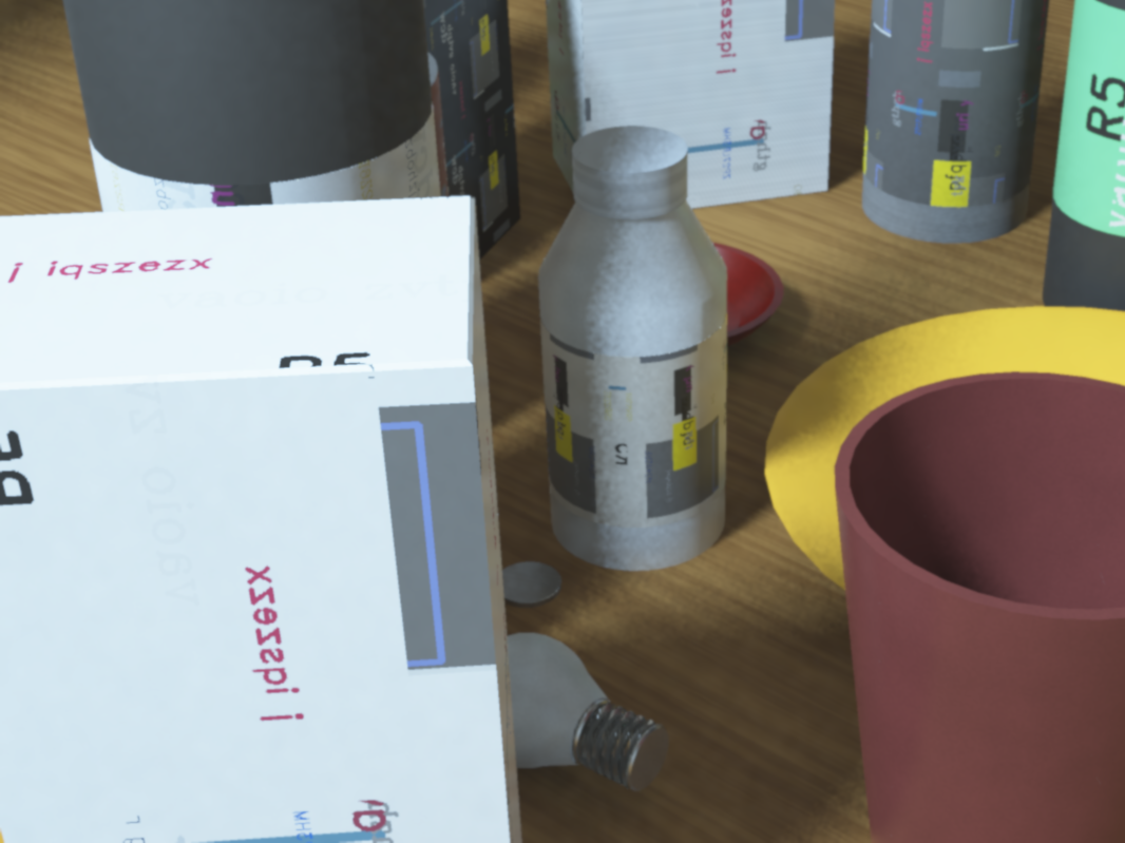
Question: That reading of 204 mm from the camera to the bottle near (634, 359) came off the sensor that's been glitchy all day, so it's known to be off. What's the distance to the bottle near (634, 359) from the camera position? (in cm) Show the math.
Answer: Actual size ≈ 5.0 cm
Opposite edges: (541, 348), (726, 348)
Apparent size = 726 - 541 = 185 px
Focal length ≈ 1820 px
Distance from the camera = focal length * actual size / apparent size = 1820 * 5.0 / 185 = 49.2 cm
